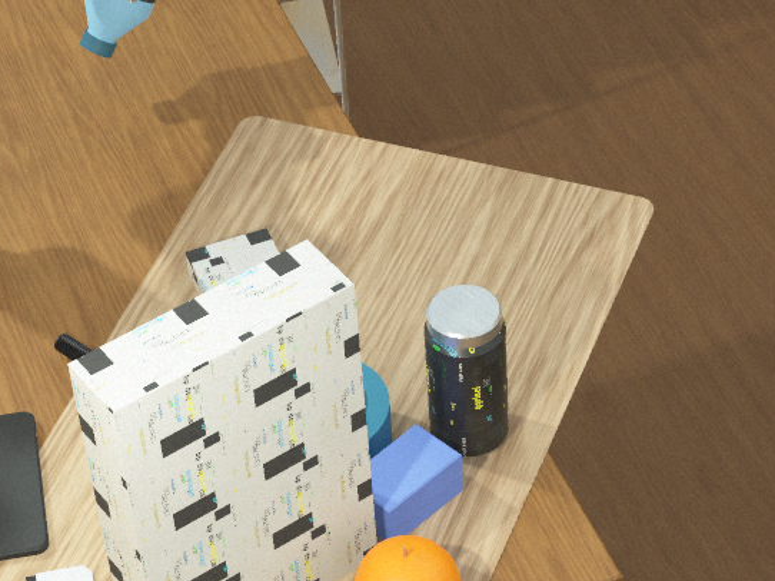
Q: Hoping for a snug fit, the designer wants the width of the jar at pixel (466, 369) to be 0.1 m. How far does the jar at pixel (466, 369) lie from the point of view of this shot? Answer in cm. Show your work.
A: True size ≈ 6.1 cm
Edge pixels: (427, 372), (507, 369)
Apparent size = √((507 - 427)² + (372 - 369)²) = 80 px
Focal length ≈ 2670 px
Distance = focal length × true size / apparent size = 2670 × 6.1 / 80 = 203.6 cm
